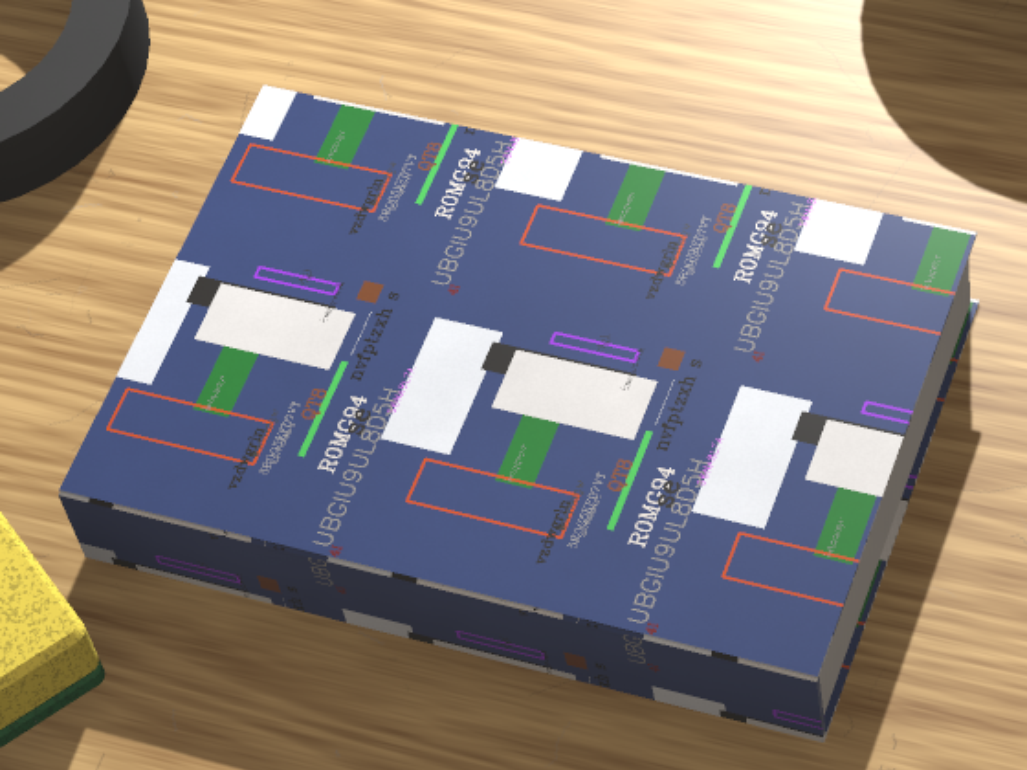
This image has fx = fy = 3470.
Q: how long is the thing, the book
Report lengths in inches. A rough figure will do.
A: 8
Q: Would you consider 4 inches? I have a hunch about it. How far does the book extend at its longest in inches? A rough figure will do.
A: 8
